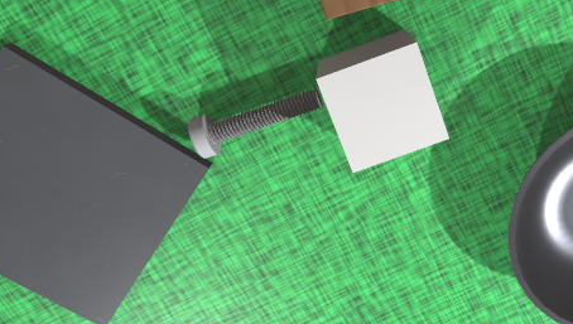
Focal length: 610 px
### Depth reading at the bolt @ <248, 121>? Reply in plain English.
The depth of the bolt @ <248, 121> is 0.272 metres.

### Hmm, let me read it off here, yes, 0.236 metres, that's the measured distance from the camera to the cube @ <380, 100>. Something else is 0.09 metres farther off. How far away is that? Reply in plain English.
Going by the figure you gave, it's 0.326 metres.

